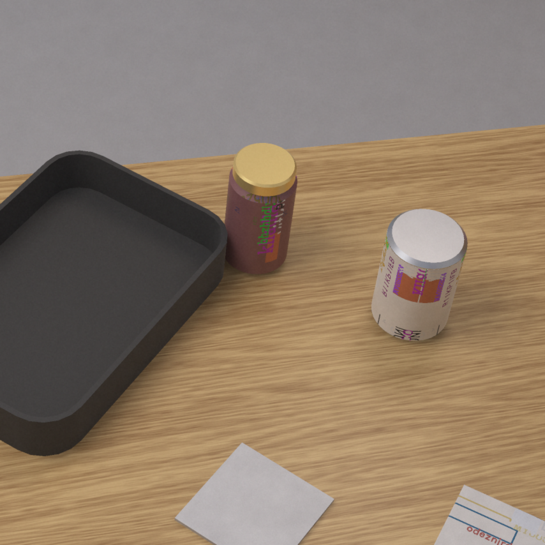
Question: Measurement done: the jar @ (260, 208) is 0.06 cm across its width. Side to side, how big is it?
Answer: I think there's been a mix-up: it looks like 0.06m, not 0.06 cm.

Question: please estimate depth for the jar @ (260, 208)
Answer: 1.41m

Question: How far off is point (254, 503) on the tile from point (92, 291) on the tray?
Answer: 0.27m

